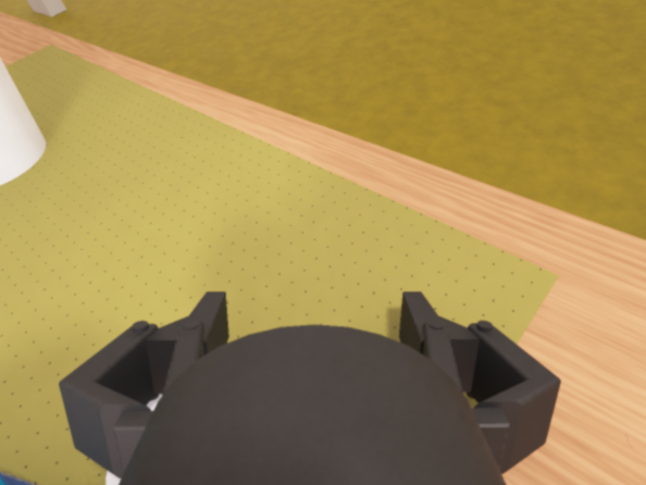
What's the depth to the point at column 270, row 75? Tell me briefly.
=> Roughly 72.2 inches from the viewpoint.
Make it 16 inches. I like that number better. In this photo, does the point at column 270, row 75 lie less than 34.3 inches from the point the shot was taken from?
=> No
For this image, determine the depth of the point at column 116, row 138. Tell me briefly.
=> 11.5 inches.
